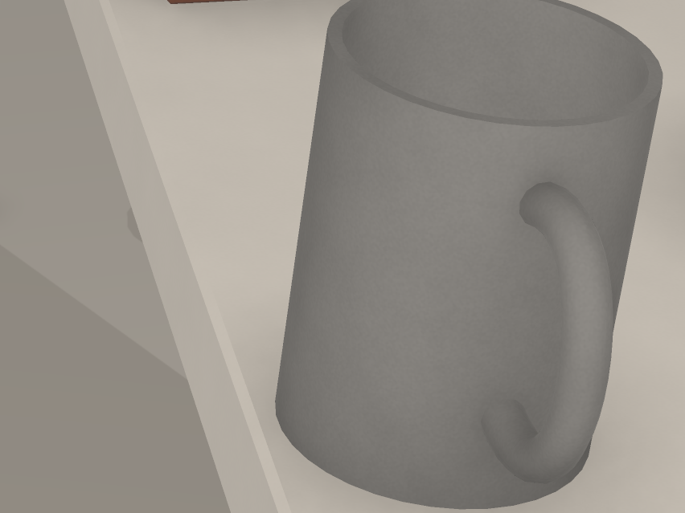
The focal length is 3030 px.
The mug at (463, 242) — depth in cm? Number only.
61.6
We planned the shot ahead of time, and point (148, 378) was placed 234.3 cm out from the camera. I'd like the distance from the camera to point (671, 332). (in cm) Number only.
72.8
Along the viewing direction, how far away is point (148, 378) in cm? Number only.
234.3
